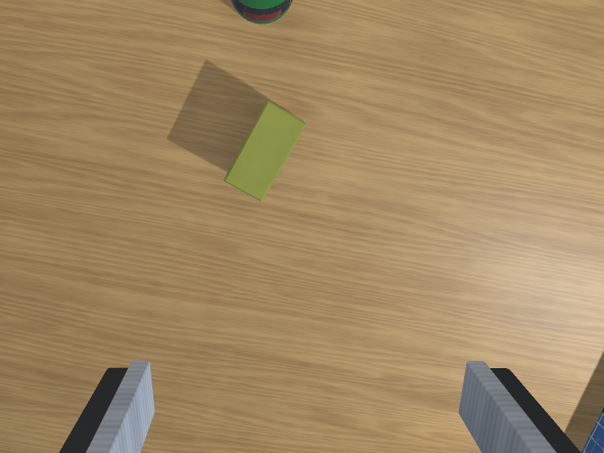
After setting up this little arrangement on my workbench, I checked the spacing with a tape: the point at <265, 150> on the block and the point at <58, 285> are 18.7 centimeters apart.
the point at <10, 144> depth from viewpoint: 27 centimeters
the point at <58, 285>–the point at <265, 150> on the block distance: 18.7 centimeters
